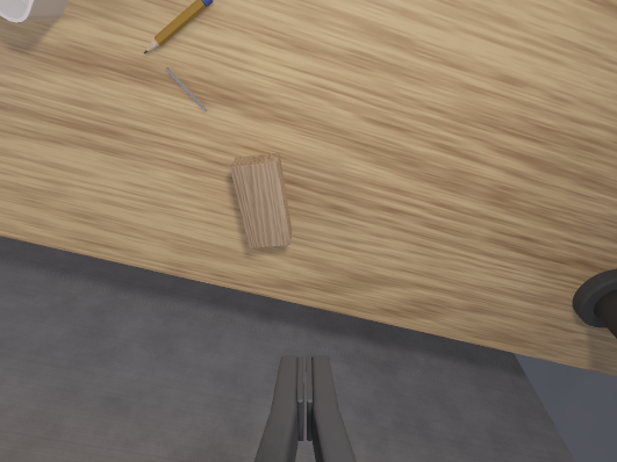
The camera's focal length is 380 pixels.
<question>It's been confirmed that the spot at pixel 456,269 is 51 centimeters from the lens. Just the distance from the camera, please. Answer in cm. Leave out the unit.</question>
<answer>51</answer>
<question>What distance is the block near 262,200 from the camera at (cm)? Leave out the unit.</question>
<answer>42.6</answer>
